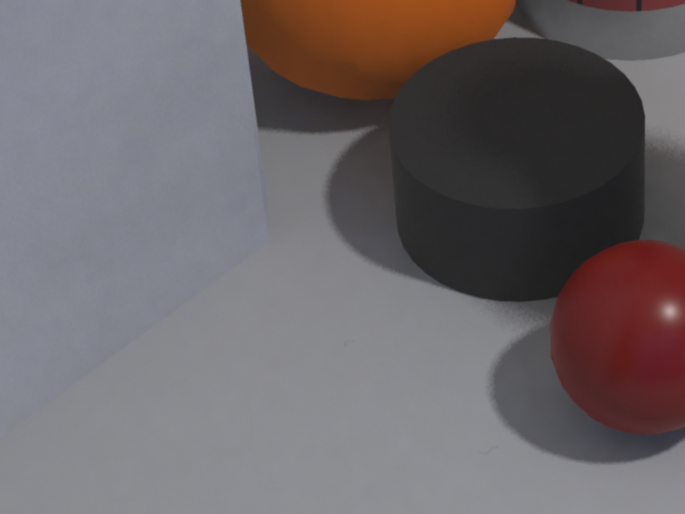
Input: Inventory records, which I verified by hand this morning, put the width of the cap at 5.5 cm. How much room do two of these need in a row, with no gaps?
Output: 11 cm.
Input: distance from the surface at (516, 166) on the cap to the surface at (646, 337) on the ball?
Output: Approximately 6.4 cm.
